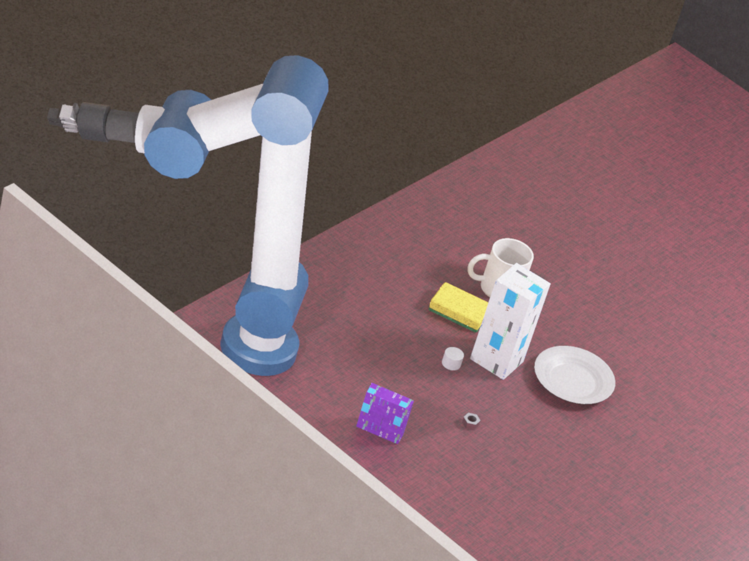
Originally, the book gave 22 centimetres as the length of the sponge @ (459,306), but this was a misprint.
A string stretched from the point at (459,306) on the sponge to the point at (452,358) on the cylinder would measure 14 centimetres.
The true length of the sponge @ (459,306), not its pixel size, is 10 centimetres.
